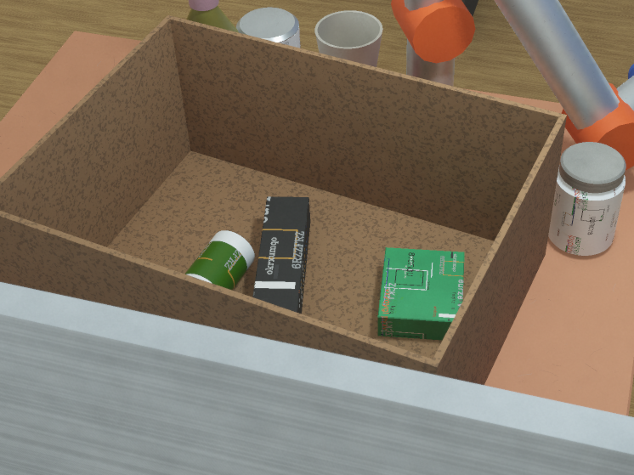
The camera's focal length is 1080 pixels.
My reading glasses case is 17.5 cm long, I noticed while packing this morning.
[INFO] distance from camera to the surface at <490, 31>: 254.3 cm.
